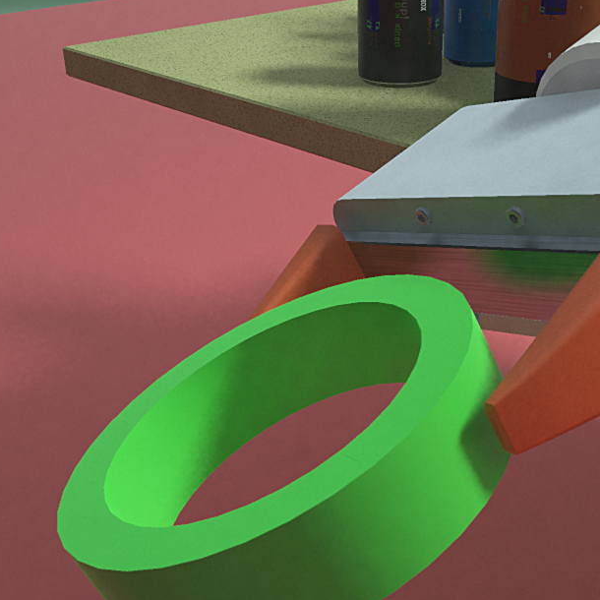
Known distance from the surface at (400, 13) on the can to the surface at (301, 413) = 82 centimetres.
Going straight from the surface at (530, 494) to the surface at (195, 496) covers 43 centimetres.
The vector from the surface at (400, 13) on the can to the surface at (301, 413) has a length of 82 centimetres.
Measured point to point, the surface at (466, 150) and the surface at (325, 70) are 62 centimetres apart.
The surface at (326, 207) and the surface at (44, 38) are 223 centimetres apart.
